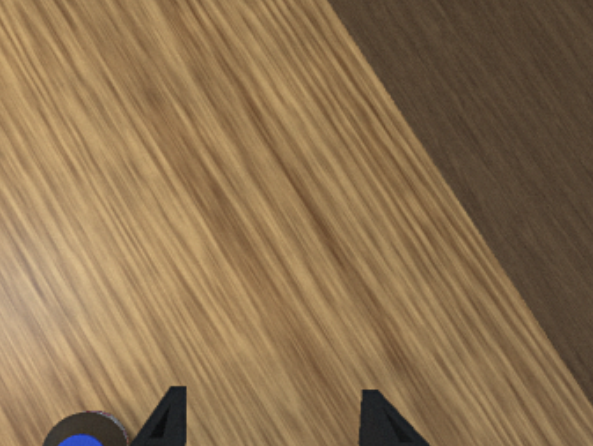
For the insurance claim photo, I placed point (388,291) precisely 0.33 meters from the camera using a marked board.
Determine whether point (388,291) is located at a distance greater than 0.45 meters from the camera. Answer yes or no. No
